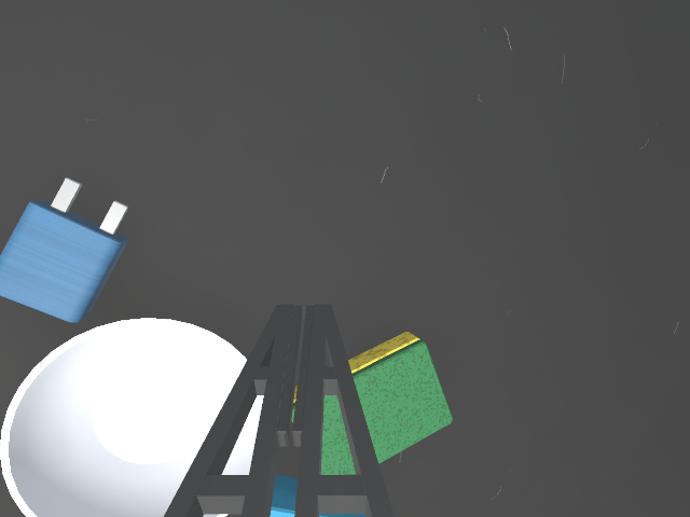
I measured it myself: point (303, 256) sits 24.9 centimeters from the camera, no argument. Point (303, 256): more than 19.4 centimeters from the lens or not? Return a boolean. true
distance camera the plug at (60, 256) 19.3 centimeters
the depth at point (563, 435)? 31.8 centimeters
